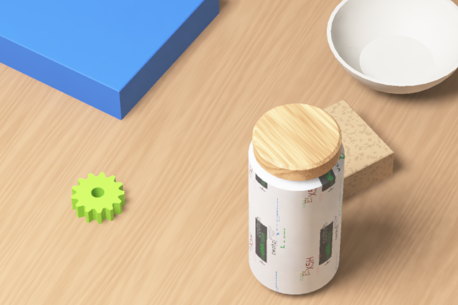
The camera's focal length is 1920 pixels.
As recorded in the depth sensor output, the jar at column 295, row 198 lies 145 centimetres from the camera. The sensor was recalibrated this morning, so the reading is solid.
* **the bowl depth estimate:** 174 centimetres.
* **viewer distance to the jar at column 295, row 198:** 145 centimetres.
